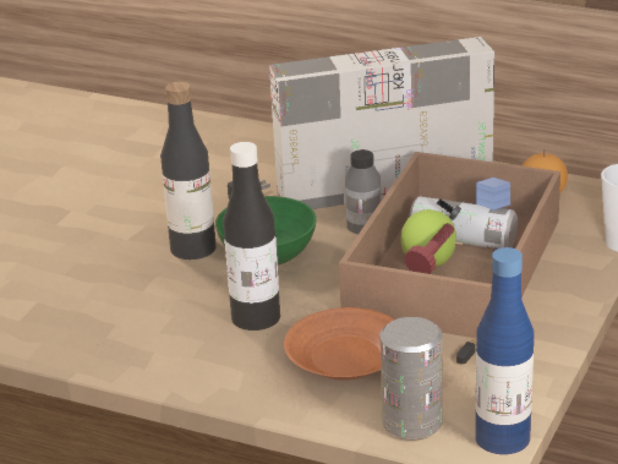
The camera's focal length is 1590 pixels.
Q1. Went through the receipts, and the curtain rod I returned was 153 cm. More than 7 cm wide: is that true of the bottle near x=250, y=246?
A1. nope

